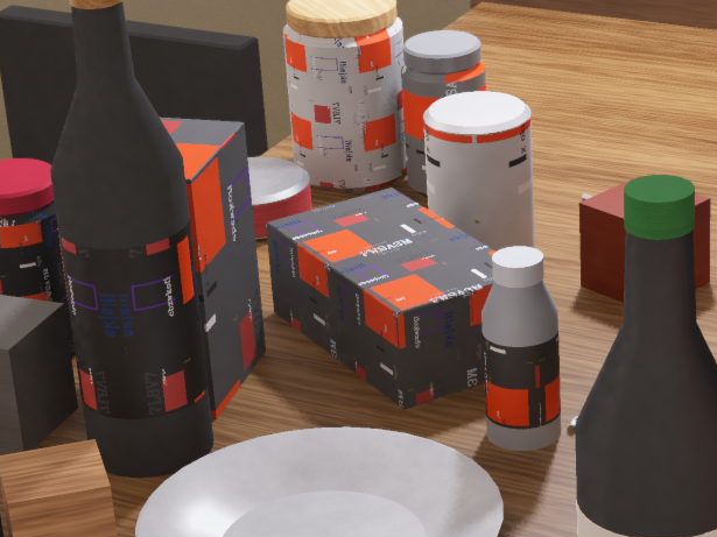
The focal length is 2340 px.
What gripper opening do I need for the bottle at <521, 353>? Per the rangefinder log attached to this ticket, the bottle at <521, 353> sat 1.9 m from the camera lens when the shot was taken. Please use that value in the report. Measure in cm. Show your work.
Depth ≈ 190.0 cm (as stated)
Endpoints: (482, 349), (558, 347)
Span in the image = √((558 - 482)² + (349 - 347)²) = 76 px
Physical span = depth · span in the image / focal length = 190.0 · 76 / 2340 = 6.2 cm
